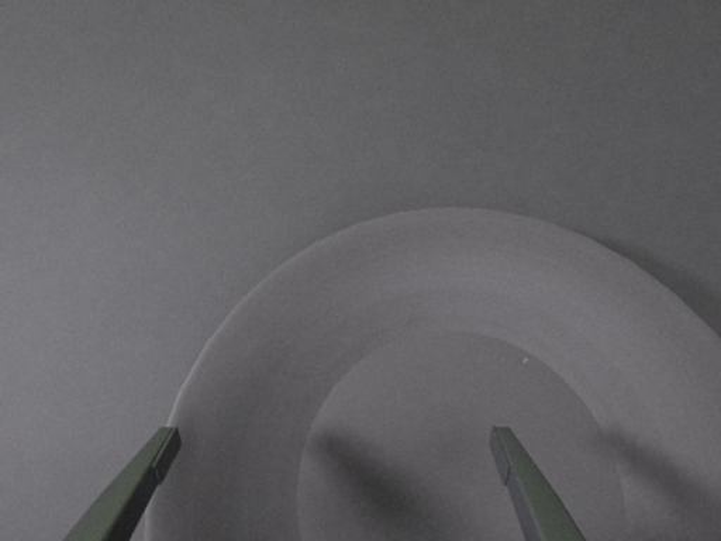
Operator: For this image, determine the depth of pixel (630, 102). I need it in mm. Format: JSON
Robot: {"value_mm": 193}
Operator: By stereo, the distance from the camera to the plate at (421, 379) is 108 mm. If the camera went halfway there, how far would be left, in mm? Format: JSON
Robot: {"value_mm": 54}
